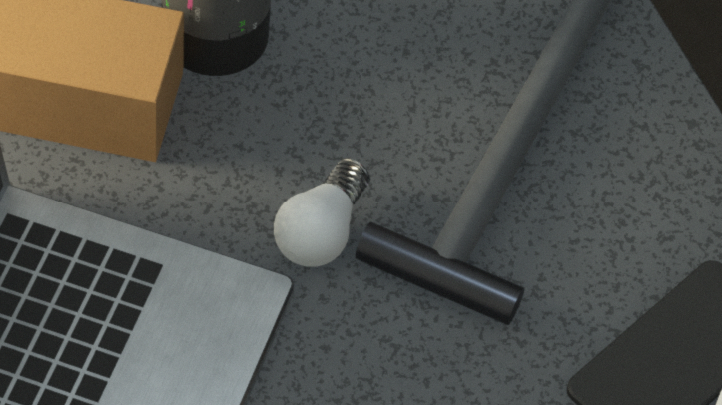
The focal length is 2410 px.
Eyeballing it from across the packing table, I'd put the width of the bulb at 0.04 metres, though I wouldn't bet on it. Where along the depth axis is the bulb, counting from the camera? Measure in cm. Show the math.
Actual span ≈ 4.1 cm
Edge pixels: (309, 191), (347, 241)
Span in the image = sqrt((347 - 309)^2 + (241 - 191)^2) = 63 px
Distance from the camera = focal length * actual span / span in the image = 2410 * 4.1 / 63 = 156.8 cm
